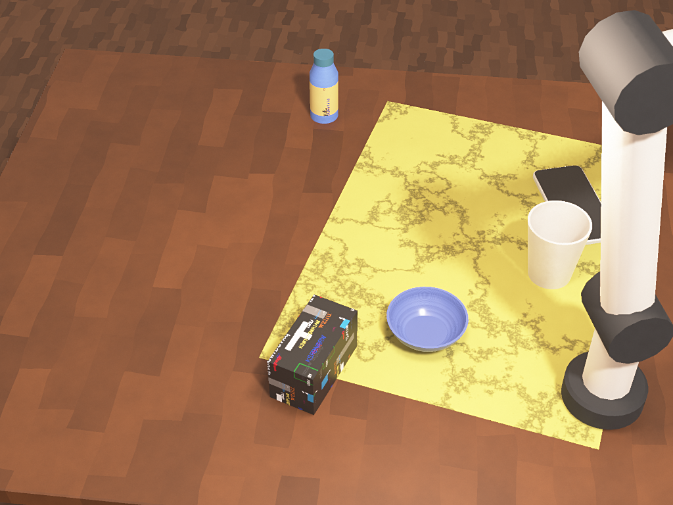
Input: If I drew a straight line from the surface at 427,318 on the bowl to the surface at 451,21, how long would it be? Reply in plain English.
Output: I get 1.856 m.
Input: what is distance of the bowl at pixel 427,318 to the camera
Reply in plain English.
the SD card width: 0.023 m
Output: I'd say 1.361 m.
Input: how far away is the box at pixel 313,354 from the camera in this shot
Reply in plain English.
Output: It's roughly 1.235 m from the lens.
